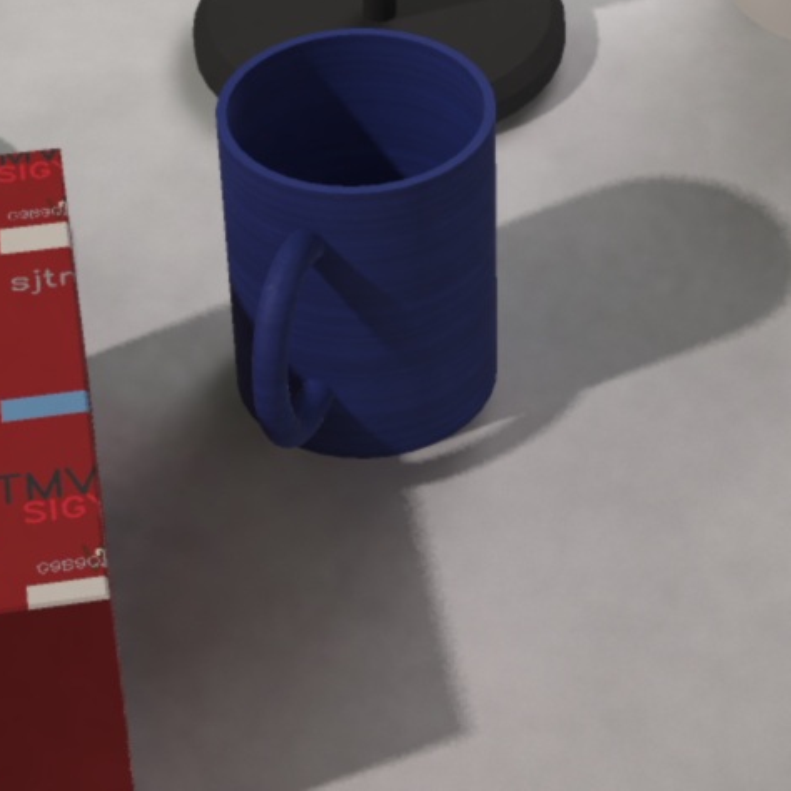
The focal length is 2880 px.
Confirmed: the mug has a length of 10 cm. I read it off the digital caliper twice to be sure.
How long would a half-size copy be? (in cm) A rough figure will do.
5
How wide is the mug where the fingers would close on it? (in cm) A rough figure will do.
6
